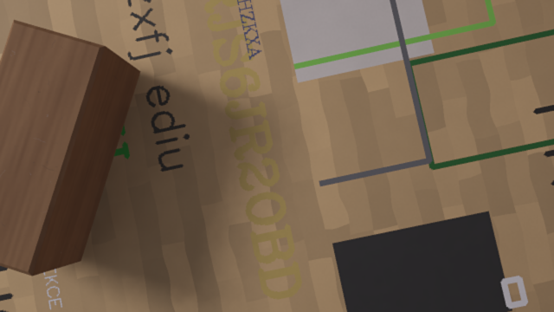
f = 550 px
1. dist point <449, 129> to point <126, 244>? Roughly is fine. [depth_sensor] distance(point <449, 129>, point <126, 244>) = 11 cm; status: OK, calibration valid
11 cm.
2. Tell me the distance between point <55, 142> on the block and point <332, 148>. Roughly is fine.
8 cm.
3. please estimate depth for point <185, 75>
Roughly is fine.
18 cm.
